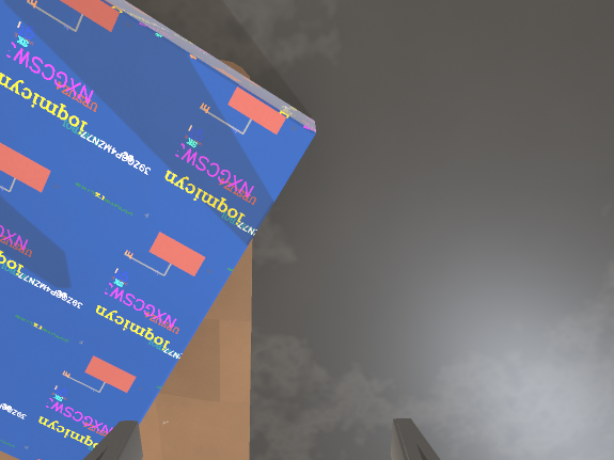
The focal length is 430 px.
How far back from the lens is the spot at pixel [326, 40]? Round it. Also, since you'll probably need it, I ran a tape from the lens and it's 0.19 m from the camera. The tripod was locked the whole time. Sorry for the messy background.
0.19 m
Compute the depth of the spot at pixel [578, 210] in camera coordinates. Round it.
around 0.21 m
